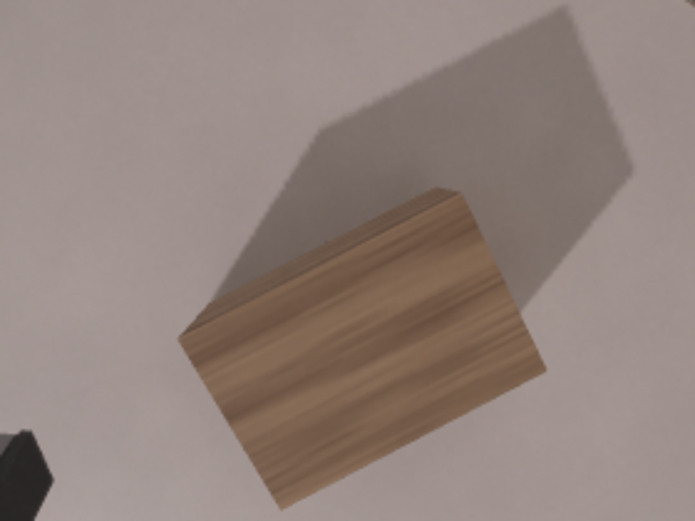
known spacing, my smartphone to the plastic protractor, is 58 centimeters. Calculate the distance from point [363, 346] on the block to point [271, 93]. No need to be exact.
10 centimeters
